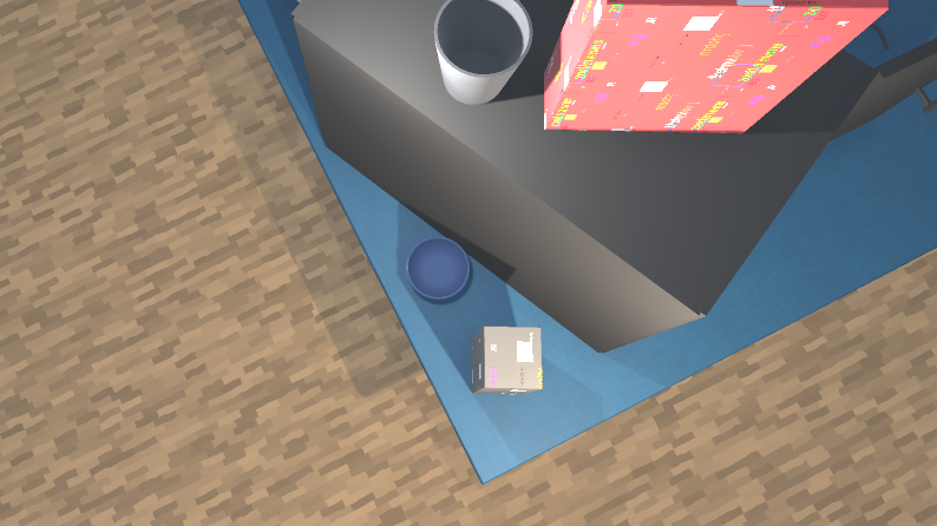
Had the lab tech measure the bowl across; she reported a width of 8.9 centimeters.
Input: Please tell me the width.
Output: 8.9 centimeters
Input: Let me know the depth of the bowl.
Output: About 139.1 centimeters
